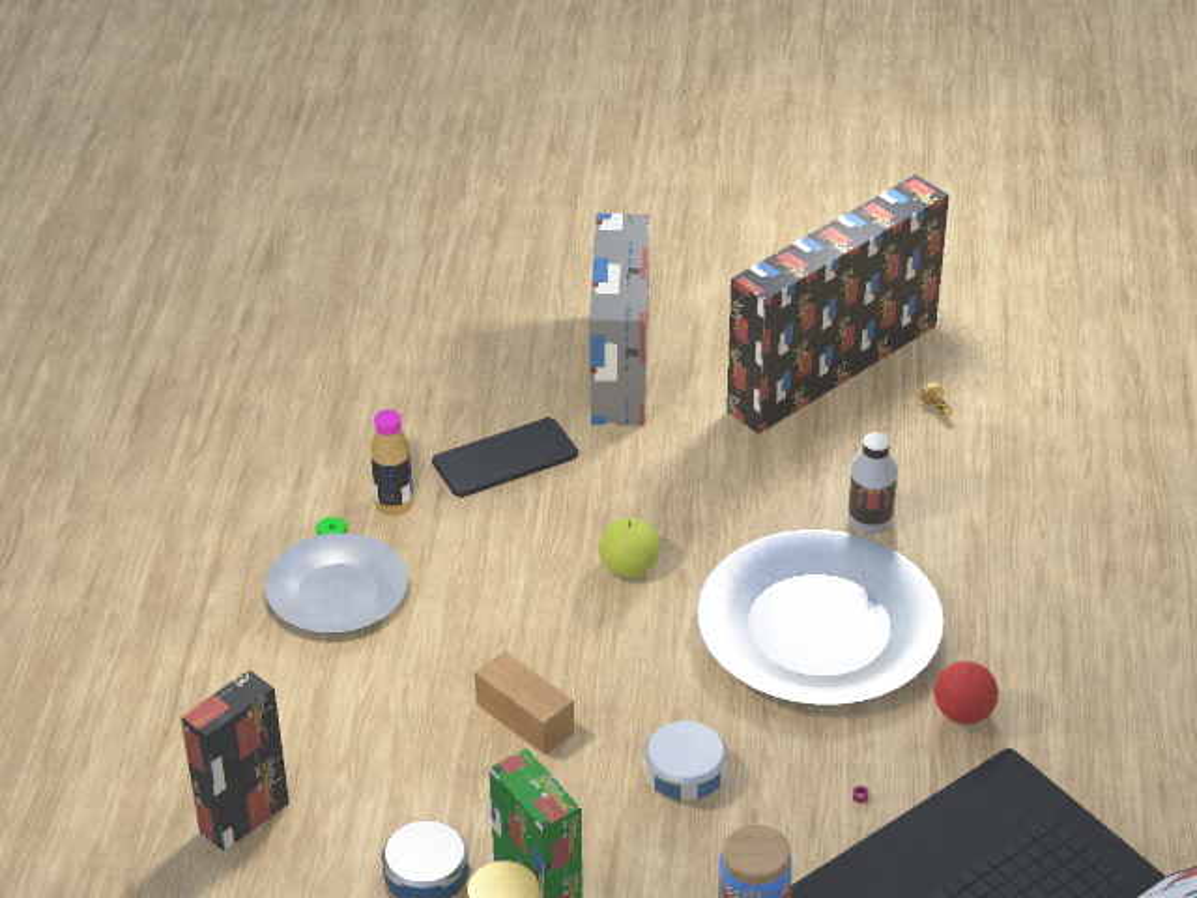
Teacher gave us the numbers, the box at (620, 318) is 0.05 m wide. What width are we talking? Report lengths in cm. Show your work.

Real span = 5.0 cm (your figure)
No estimate is needed, so the answer is 5.0 cm.
